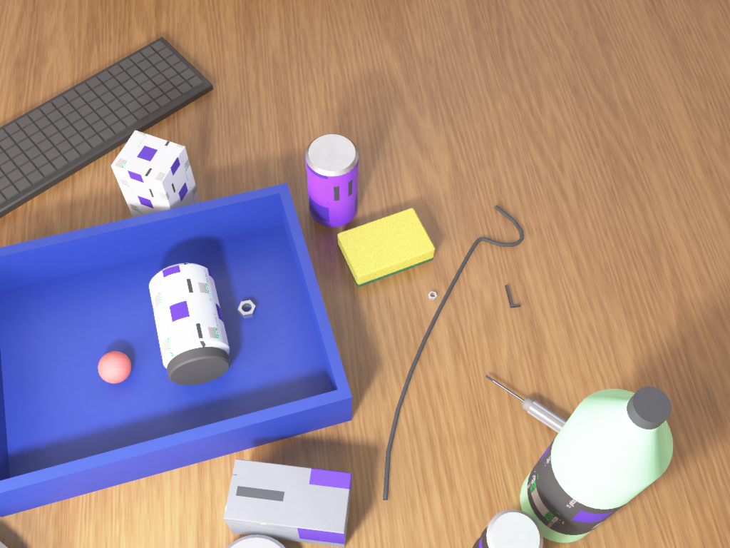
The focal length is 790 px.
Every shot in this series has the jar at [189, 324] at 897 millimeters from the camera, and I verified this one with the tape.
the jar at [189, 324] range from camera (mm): 897
